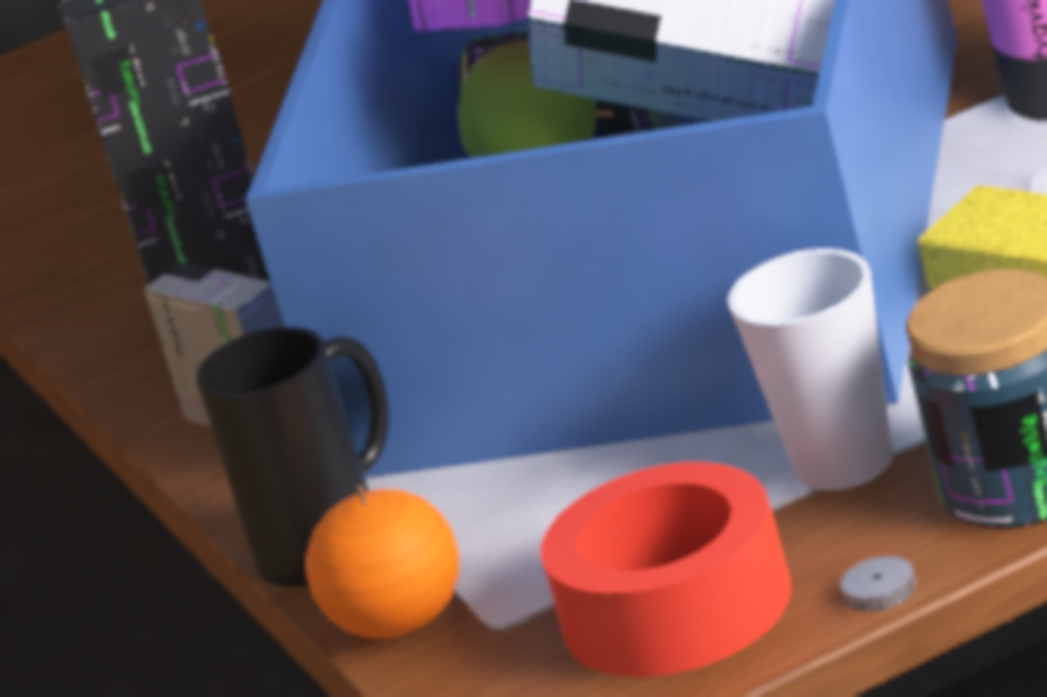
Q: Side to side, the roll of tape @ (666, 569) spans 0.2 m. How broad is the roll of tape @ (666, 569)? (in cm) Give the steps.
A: Real size = 20.0 cm, as given
No estimate is needed, so the answer is 20.0 cm.
